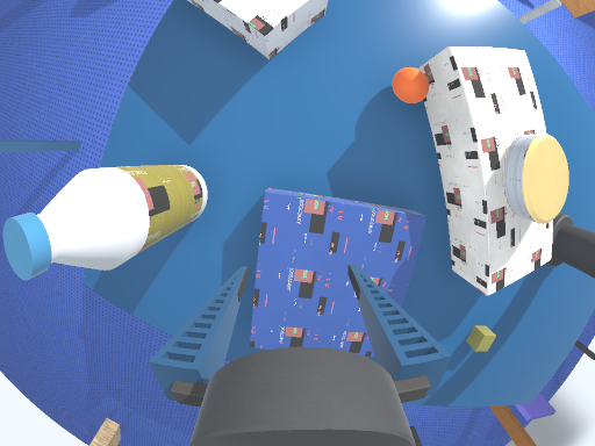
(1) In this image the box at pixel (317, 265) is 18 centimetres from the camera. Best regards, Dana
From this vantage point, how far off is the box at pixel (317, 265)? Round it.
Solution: 18 centimetres.
